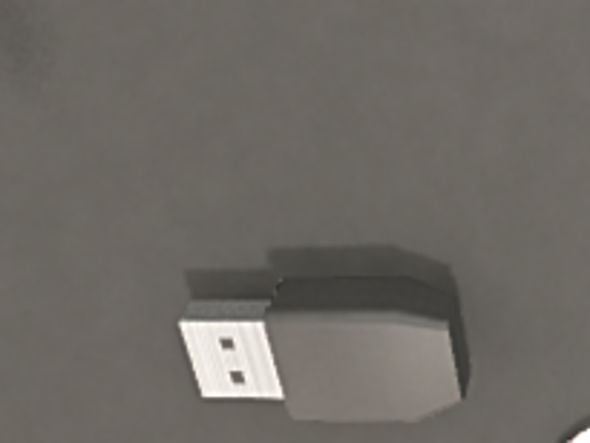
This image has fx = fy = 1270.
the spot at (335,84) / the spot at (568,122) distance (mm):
26
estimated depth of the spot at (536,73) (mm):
132
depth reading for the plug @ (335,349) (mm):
148
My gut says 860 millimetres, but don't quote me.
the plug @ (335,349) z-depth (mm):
148
